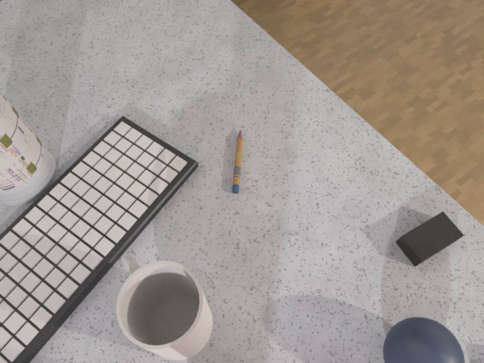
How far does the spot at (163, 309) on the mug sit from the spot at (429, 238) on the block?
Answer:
12.1 in.
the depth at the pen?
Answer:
20.5 in.
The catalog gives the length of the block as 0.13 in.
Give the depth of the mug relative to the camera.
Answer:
17.3 in.
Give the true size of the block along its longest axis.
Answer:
About 2.6 in, going by the photo. Is 0.13 in a typo?
